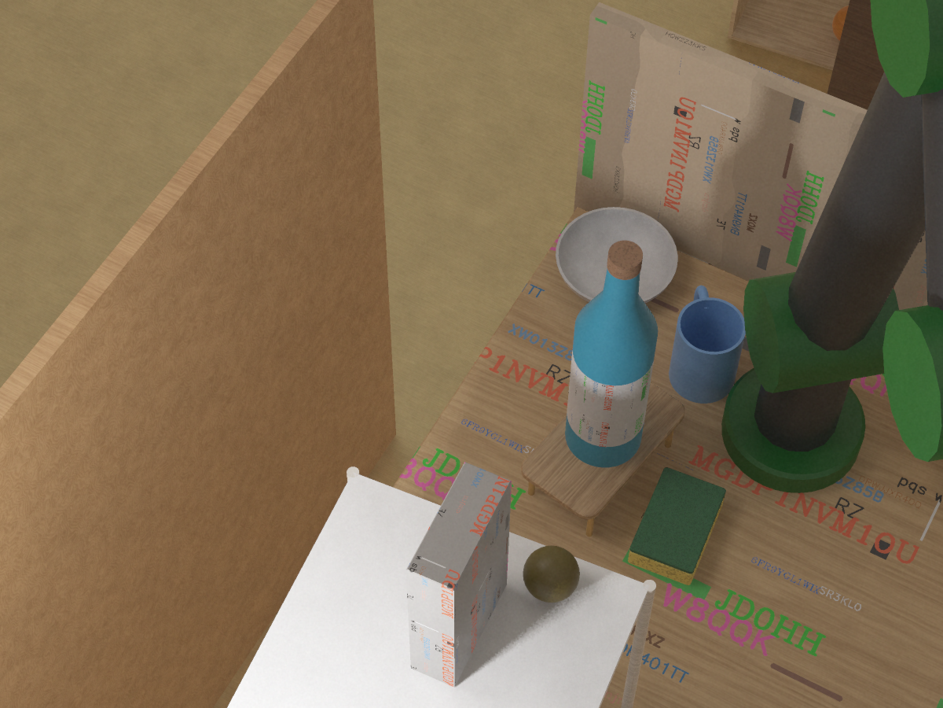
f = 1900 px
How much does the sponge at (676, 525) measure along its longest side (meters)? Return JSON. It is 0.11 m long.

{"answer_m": 0.11}

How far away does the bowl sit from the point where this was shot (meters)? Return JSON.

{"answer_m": 2.18}

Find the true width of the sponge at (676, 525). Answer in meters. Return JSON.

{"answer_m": 0.07}

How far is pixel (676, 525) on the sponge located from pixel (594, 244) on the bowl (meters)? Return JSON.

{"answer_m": 0.38}

